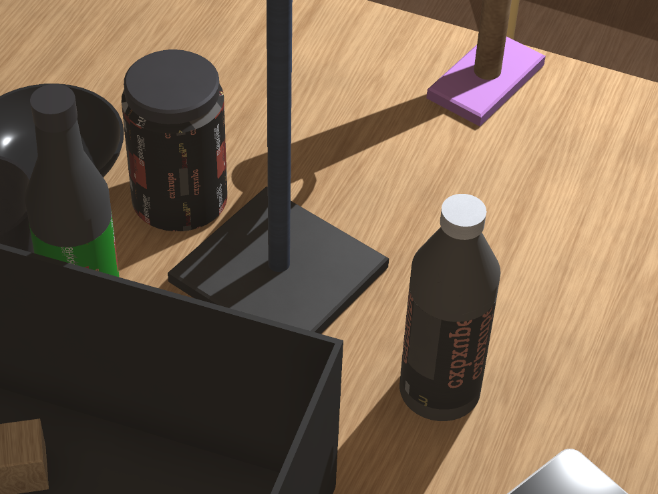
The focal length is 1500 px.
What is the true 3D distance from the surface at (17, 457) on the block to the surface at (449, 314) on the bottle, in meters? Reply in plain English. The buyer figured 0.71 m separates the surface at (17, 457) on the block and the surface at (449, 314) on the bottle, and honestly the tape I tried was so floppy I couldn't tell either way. 0.316 m
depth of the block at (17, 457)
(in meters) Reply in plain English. 1.045 m, roughly.
